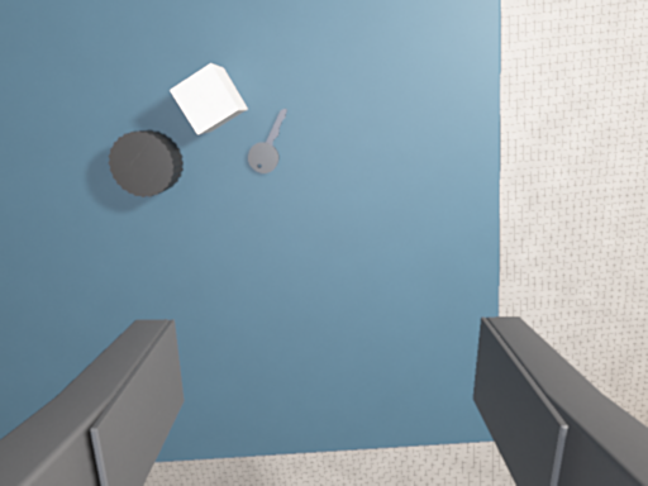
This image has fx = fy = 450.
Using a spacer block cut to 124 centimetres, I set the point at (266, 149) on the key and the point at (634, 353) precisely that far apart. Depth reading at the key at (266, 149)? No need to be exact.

38 centimetres.

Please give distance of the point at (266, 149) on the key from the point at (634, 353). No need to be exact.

Straight line: 124 centimetres.

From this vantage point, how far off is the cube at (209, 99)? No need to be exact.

That's 34 centimetres.

